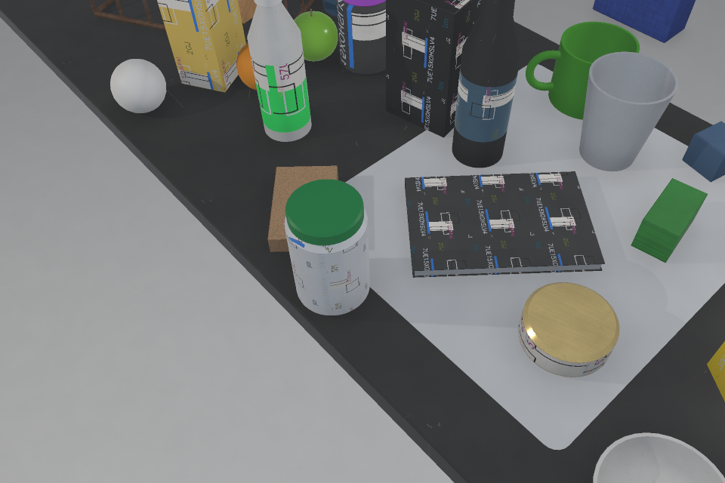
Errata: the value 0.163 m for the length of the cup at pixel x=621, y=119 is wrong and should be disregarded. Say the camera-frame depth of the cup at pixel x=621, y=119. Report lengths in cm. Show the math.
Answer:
Actual size ~ 12.8 cm
Edges: (584, 159), (647, 55)
Size in pixels = sqrt((647 - 584)**2 + (159 - 55)**2) = 122 px
Focal length ~ 650 px
Depth = focal length * actual size / size in pixels = 650 * 12.8 / 122 = 68.2 cm
